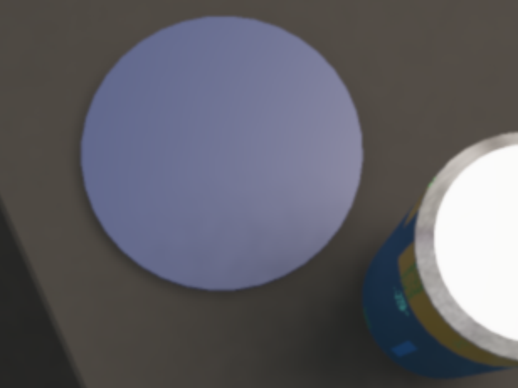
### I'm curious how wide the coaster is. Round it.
10 cm.

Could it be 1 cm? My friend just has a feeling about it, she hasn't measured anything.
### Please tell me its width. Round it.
10 cm.

